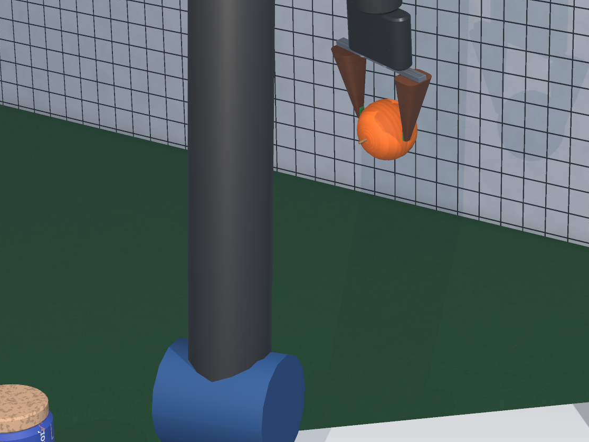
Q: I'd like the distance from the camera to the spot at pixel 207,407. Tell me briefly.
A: Somewhere near 6.3 ft.
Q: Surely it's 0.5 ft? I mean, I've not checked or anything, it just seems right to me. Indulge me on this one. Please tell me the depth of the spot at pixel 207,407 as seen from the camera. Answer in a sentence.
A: I'd estimate 6.3 ft.
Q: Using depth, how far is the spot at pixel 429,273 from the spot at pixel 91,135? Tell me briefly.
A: Close to 4 ft.
